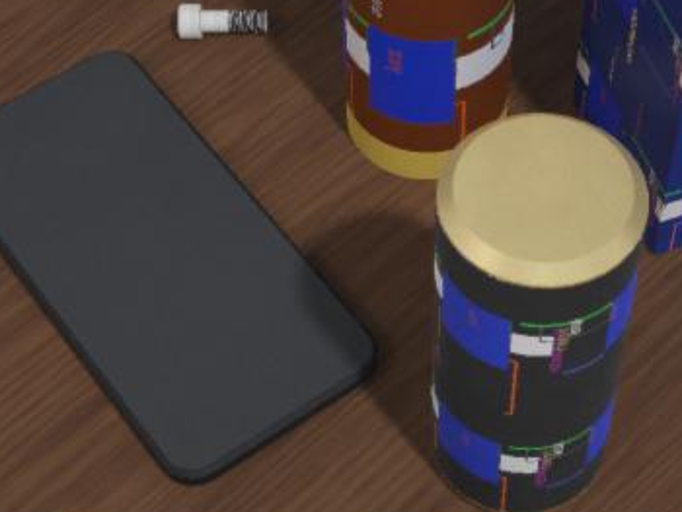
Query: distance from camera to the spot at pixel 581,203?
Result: approx. 460 millimeters
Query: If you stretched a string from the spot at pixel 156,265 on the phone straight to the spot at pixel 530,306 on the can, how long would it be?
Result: approx. 180 millimeters
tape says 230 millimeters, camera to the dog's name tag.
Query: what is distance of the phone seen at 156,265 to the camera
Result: approx. 605 millimeters
